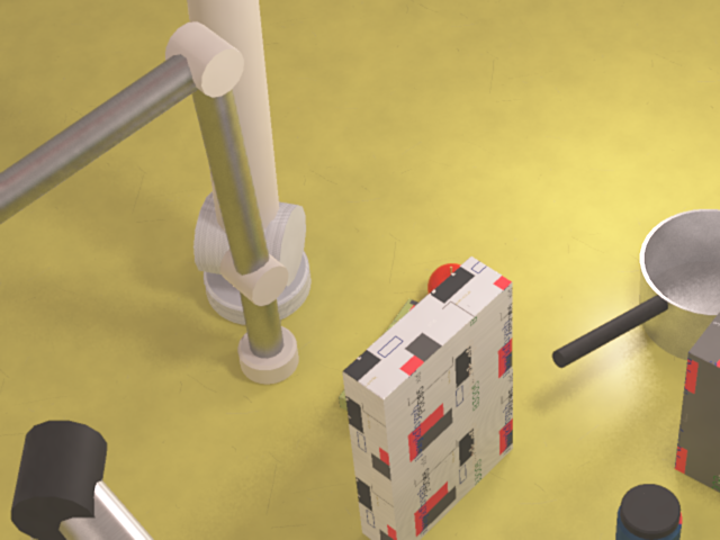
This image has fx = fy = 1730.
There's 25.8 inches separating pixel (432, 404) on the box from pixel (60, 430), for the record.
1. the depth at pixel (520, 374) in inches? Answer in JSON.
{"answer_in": 82.4}
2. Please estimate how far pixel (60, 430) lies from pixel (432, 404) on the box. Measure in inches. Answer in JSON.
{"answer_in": 25.8}
